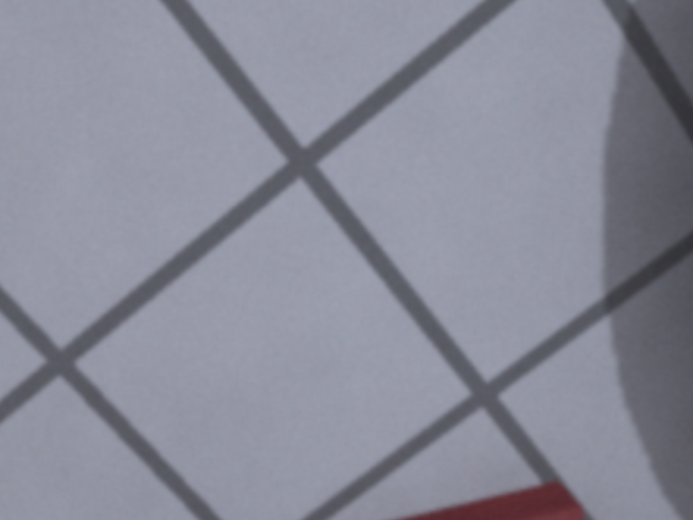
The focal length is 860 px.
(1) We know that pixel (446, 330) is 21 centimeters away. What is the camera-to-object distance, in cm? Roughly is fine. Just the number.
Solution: 21
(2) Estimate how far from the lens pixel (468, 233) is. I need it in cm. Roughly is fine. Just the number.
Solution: 21
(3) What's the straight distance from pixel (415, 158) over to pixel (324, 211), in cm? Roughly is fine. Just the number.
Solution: 2
